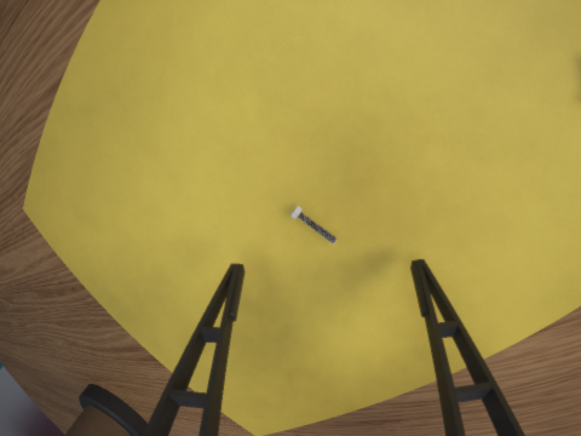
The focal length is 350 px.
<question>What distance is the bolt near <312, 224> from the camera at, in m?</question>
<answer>Looks like 0.134 metres.</answer>
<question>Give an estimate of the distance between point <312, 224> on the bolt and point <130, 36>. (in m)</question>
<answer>Just about 0.112 metres.</answer>
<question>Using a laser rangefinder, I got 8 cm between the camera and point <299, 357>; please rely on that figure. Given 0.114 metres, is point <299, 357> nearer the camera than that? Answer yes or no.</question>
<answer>Yes.</answer>
